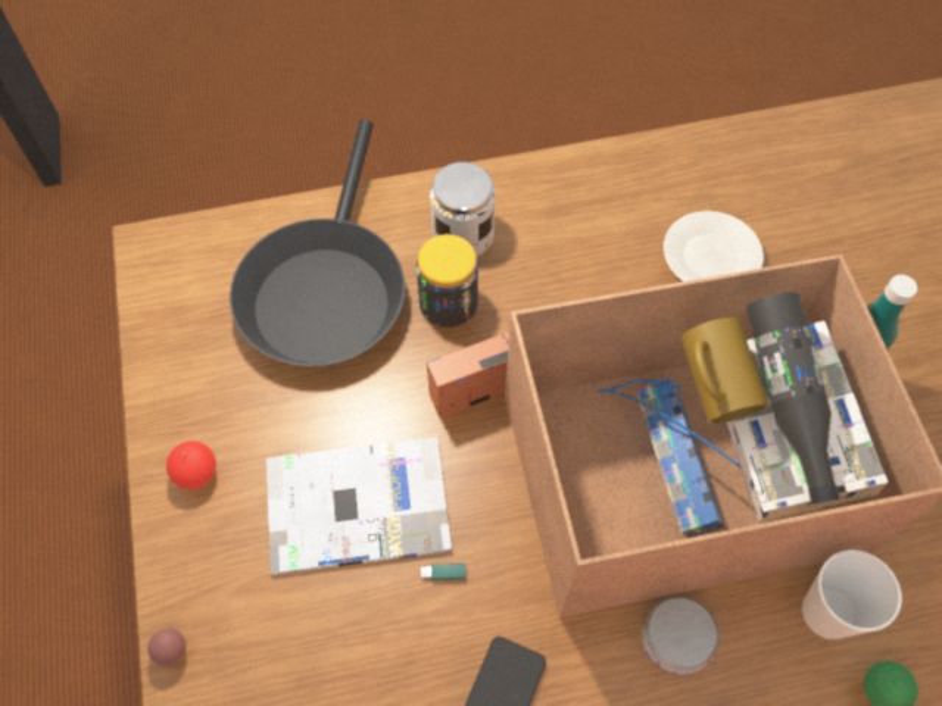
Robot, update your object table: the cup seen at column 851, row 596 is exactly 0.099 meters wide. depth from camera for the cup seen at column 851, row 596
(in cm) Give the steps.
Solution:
Actual size ~ 9.9 cm (from the question)
Opposite edges: (802, 605), (896, 581)
Apparent size = sqrt((896 - 802)**2 + (605 - 581)**2) = 97 px
Focal length ~ 960 px
Distance from the camera = focal length * actual size / apparent size = 960 * 9.9 / 97 = 98.0 cm
